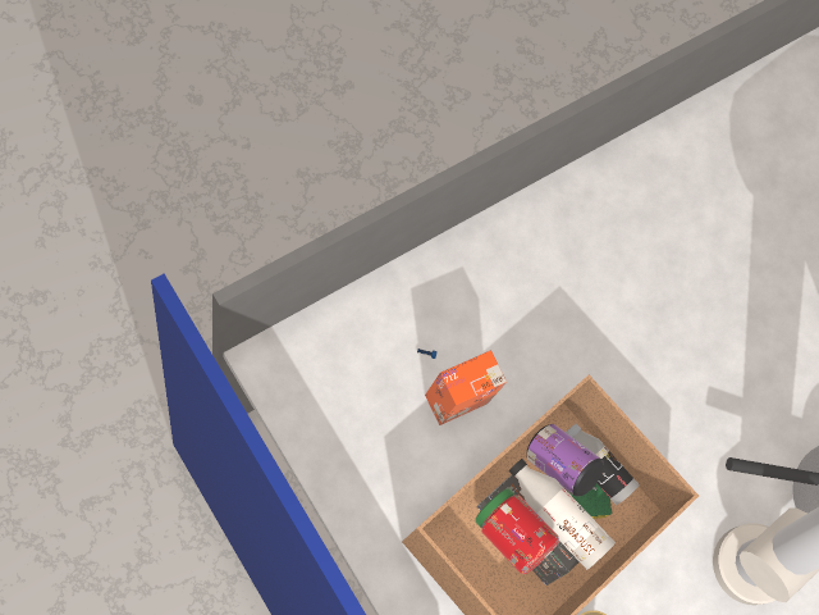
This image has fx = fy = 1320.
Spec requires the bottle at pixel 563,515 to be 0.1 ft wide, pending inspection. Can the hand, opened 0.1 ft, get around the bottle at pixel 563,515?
no
